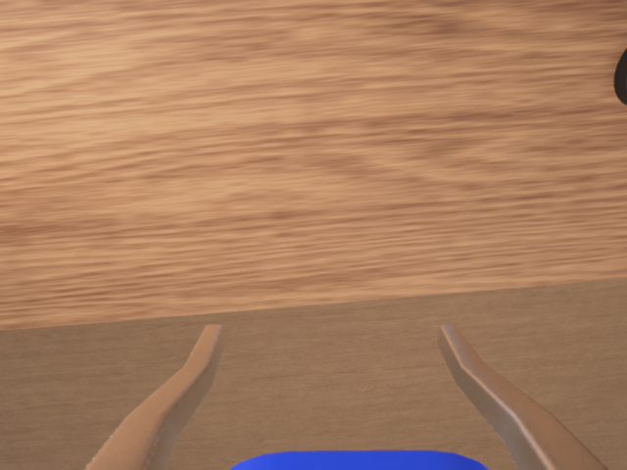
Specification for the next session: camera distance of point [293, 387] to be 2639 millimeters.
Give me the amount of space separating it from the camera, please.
~1980 millimeters
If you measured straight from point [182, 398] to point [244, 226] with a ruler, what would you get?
~385 millimeters
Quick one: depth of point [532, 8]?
~369 millimeters
